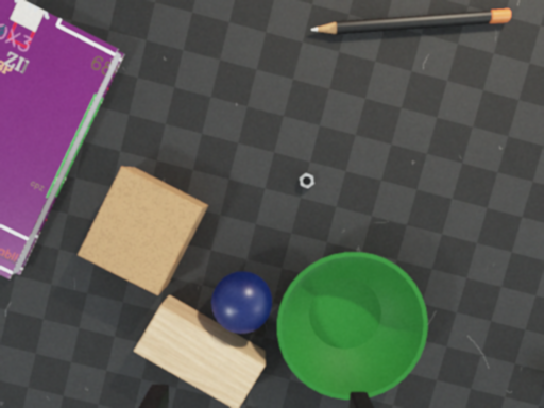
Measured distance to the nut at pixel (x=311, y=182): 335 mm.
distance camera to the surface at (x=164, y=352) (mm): 318
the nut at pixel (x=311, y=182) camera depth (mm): 335
